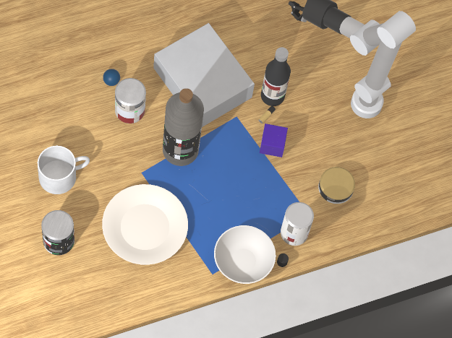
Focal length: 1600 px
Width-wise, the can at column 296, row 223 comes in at 0.06 m.
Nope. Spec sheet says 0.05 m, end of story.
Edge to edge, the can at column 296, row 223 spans 0.05 m.
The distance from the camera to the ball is 3.1 m.
